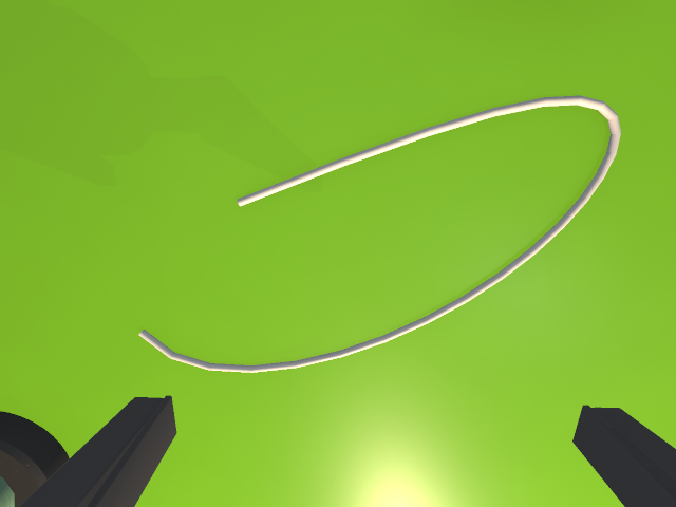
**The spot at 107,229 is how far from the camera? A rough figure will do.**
around 7 inches

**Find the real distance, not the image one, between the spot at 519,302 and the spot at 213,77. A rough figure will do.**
around 8 inches

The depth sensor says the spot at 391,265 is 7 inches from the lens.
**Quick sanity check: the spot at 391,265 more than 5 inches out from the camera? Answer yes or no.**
yes

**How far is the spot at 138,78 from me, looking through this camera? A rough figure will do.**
around 6 inches

